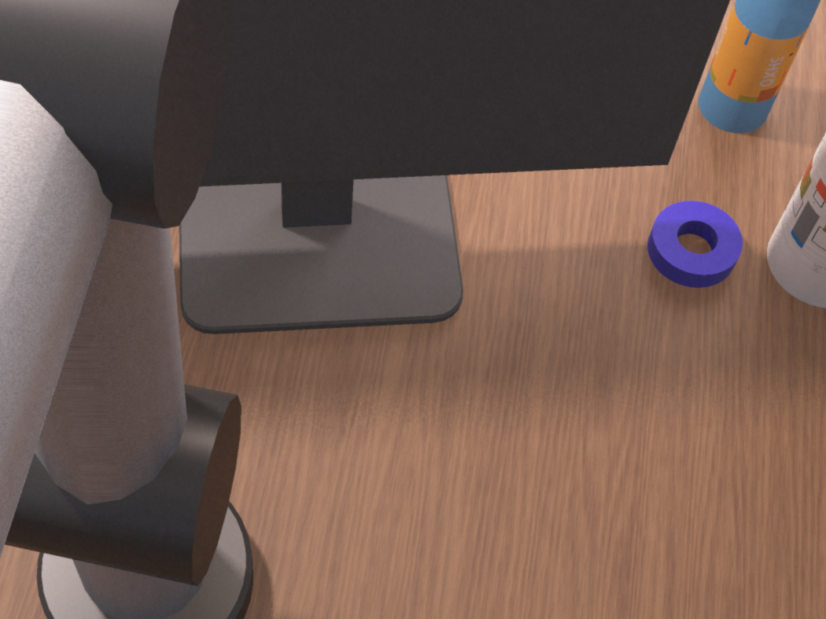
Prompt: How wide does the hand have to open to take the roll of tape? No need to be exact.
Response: approximately 0.07 meters

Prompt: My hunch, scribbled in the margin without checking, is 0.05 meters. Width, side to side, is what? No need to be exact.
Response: approximately 0.07 meters

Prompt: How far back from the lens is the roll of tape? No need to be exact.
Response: approximately 1.05 meters

